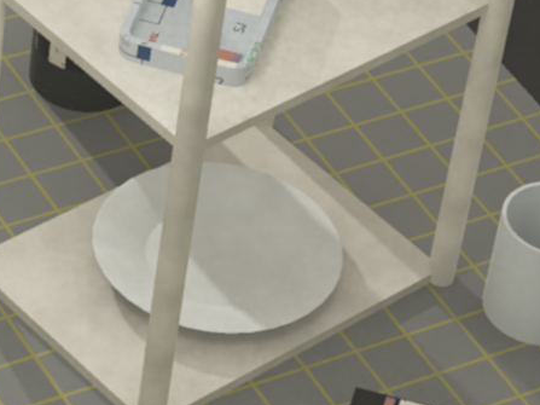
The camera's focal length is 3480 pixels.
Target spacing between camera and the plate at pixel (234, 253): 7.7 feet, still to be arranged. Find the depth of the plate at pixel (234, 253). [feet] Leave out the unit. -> 8.7
